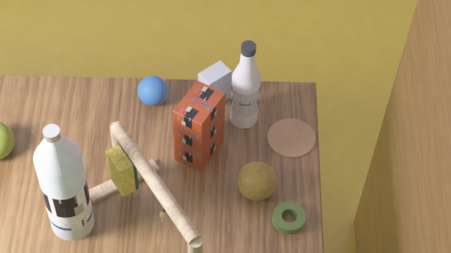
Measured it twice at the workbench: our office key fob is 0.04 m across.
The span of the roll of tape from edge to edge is 0.06 m.
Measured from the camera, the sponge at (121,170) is 1.68 m away.
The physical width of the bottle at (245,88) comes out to 0.06 m.
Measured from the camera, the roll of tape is 1.79 m away.
